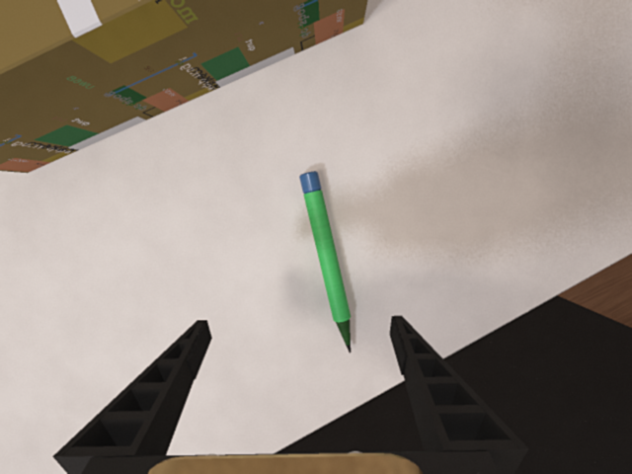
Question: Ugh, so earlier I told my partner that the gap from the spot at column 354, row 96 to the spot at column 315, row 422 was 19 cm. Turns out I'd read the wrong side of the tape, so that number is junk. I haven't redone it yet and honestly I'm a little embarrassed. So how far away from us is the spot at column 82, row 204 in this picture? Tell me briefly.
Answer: Looks like 19.4 cm.

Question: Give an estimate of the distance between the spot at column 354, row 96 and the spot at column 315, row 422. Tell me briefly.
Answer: Straight line: 22.2 cm.

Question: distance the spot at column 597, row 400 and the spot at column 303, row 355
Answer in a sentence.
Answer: I'd say 36.9 cm.

